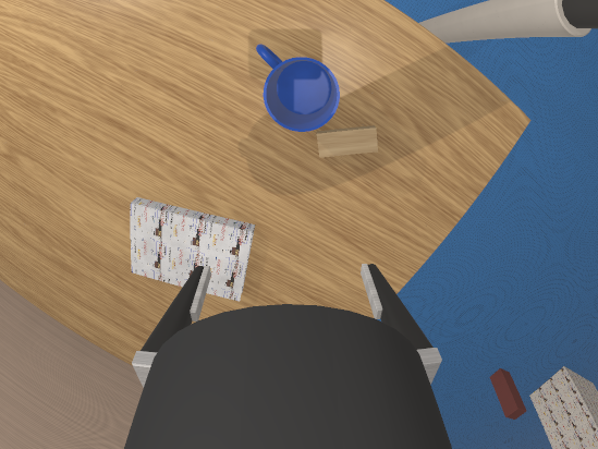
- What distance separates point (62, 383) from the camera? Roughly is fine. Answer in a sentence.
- The camera is separated from point (62, 383) by 58cm.
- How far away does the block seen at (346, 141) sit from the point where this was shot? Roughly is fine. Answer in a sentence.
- The z-distance from the camera to the block seen at (346, 141) is 45cm.
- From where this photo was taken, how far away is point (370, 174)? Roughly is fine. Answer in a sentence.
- Measured from the camera, point (370, 174) is 49cm away.
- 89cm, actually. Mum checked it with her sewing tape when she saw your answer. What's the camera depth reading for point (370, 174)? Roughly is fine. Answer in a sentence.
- The z-distance from the camera to point (370, 174) is 89cm.
